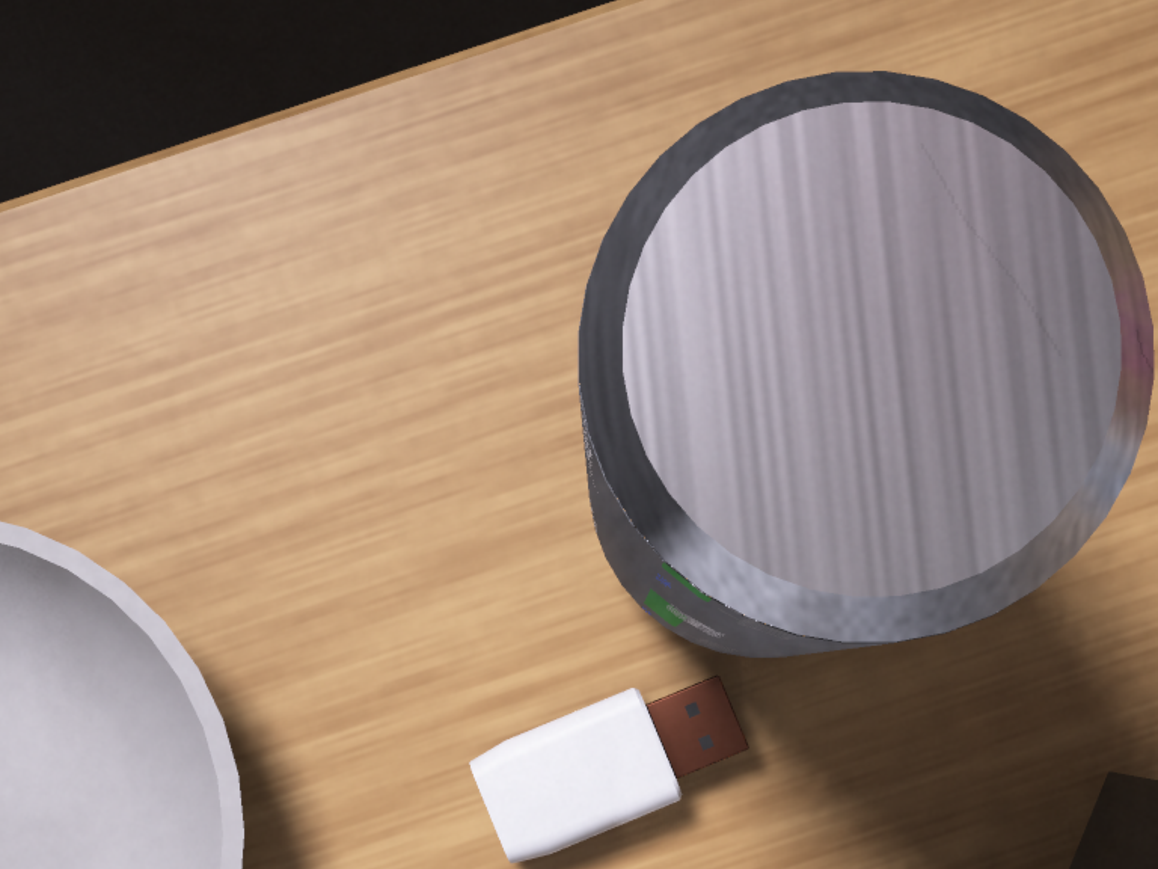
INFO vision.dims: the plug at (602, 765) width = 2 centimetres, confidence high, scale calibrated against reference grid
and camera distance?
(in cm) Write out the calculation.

Actual size = 2.0 cm (as stated)
Endpoints: (588, 706), (635, 818)
Apparent size = √((635 − 588)² + (818 − 706)²) = 121 px
Focal length ≈ 2090 px
Depth = focal length × actual size ÷ apparent size = 2090 × 2.0 ÷ 121 = 34.5 cm
